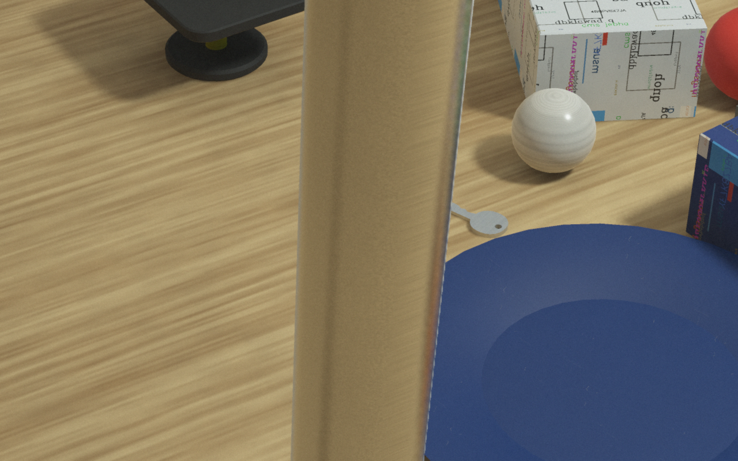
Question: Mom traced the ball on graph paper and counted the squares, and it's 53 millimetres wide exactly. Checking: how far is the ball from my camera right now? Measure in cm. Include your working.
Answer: Actual span = 5.3 cm (from the question)
Edge pixels: (511, 130), (595, 130)
Apparent span = 595 - 511 = 84 px
Focal length: about 1900 px
Distance = focal length * actual span / apparent span = 1900 * 5.3 / 84 = 119.9 cm
